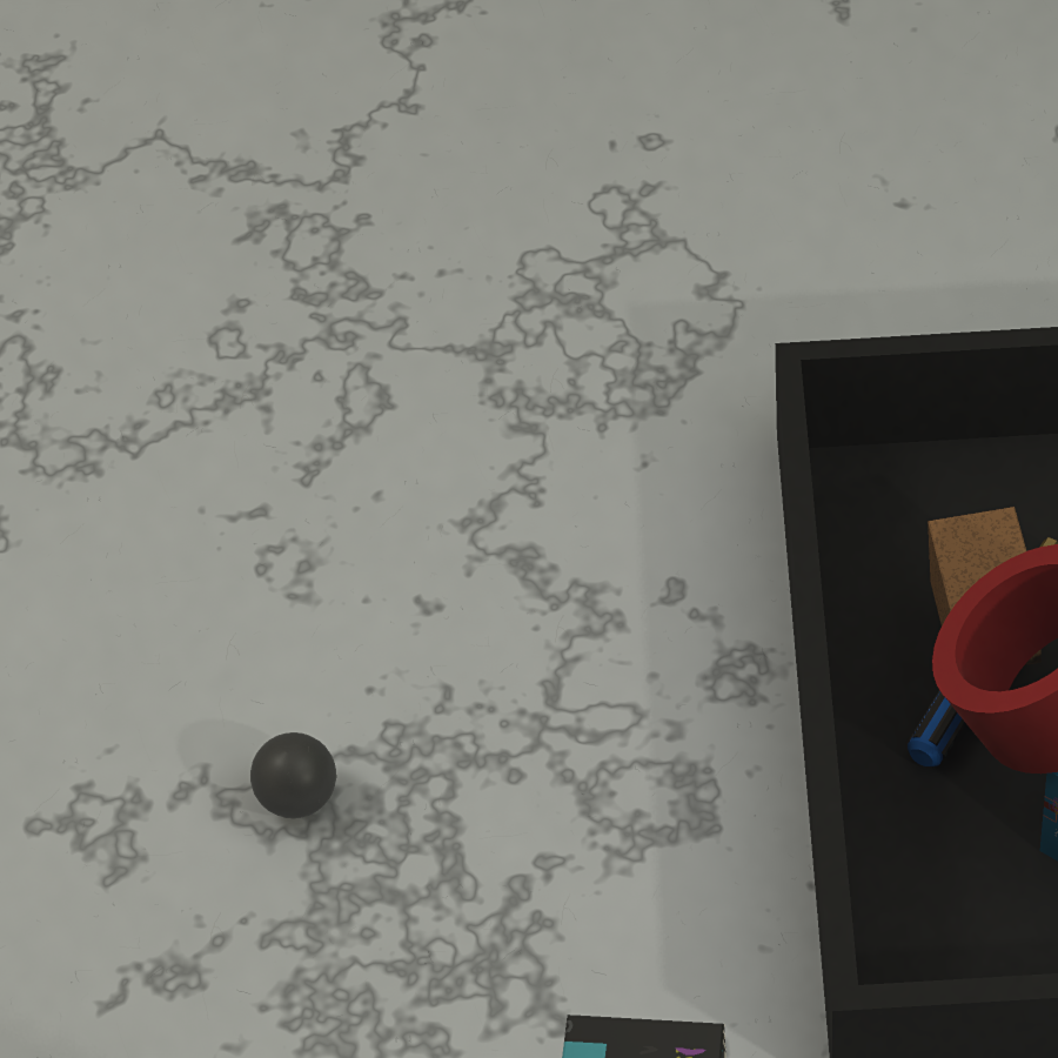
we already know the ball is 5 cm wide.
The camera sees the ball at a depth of 197 cm.
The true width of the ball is 5 cm.
